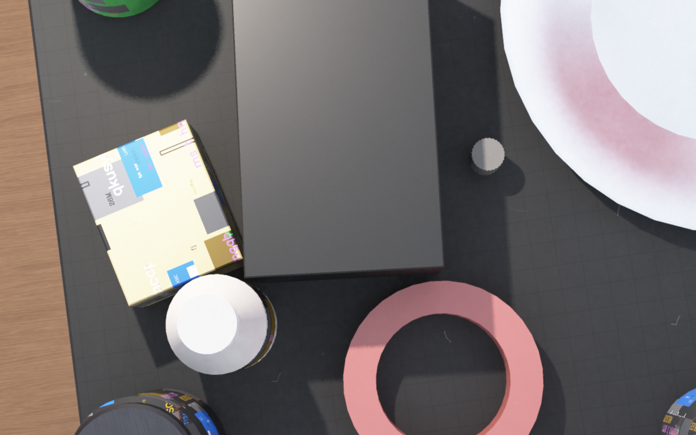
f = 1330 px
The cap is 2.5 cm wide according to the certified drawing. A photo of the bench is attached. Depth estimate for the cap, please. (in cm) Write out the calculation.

Physical size ≈ 2.5 cm (your figure)
Endpoints: (472, 149), (500, 163)
Size in pixels = sqrt((500 - 472)^2 + (163 - 149)^2) = 31 px
Distance = focal length * physical size / size in pixels = 1330 * 2.5 / 31 = 107.3 cm
